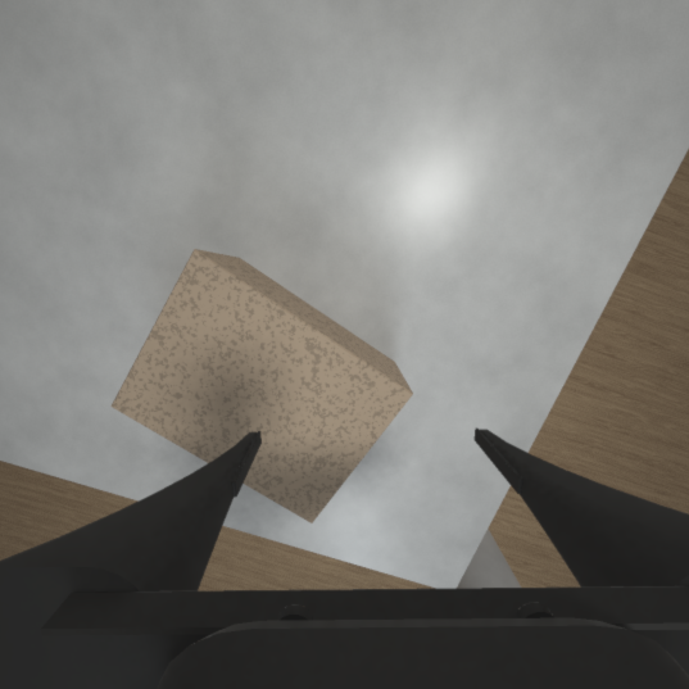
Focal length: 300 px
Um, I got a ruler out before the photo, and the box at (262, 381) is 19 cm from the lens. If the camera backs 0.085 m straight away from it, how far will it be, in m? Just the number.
0.275
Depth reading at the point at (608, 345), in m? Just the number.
1.239
